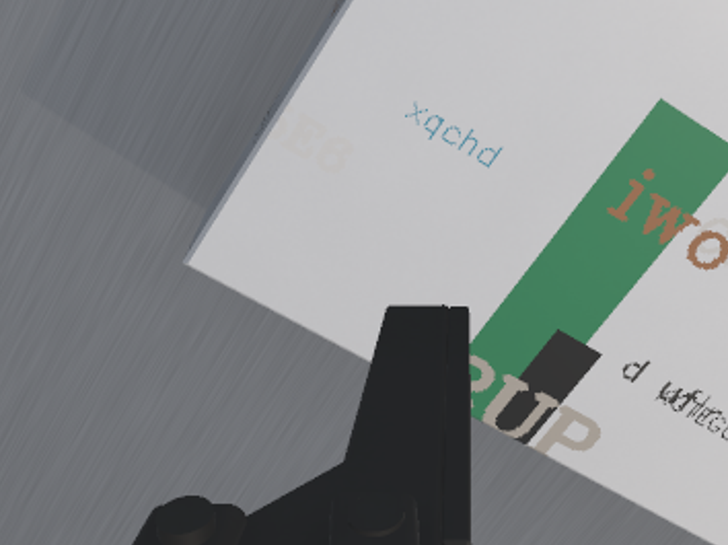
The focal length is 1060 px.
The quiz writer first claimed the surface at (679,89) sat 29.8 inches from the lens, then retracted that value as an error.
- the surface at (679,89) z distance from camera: 6 inches.
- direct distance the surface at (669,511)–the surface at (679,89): 3.2 inches.
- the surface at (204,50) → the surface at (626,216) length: 2.9 inches.
